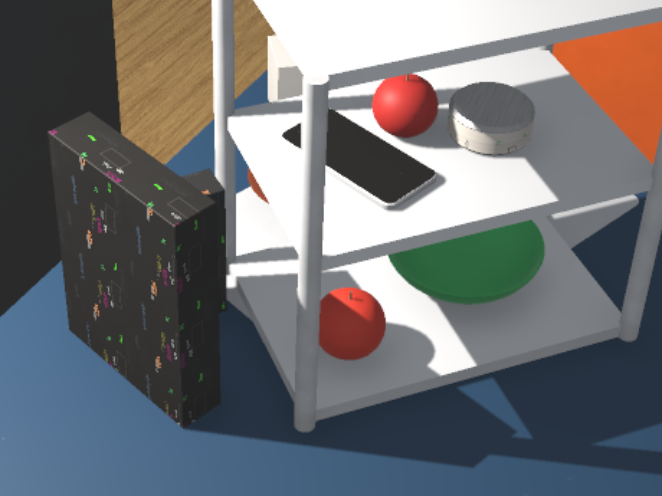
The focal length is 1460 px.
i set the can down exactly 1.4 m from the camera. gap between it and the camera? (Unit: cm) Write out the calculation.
Distance from the camera = 140.0 cm, as given
Answer: 140.0 cm
